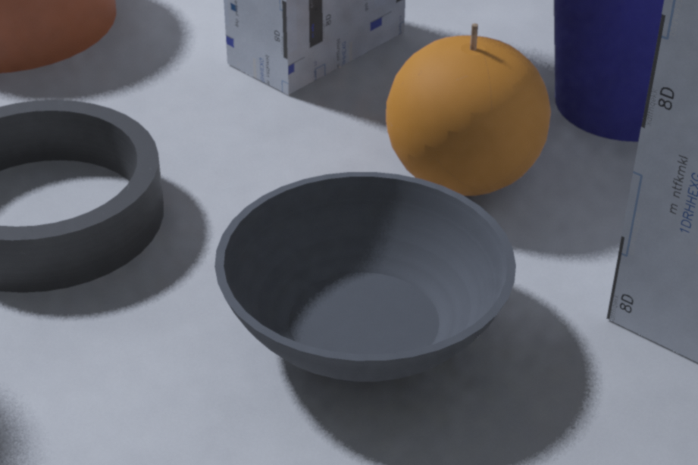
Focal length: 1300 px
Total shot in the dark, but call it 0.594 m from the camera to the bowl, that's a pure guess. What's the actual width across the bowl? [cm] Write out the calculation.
Distance ≈ 42.9 cm
Edges: (217, 276), (514, 276)
Size in the image = 514 - 217 = 297 px
True size = distance · size in the image / focal length = 42.9 · 297 / 1300 = 9.8 cm
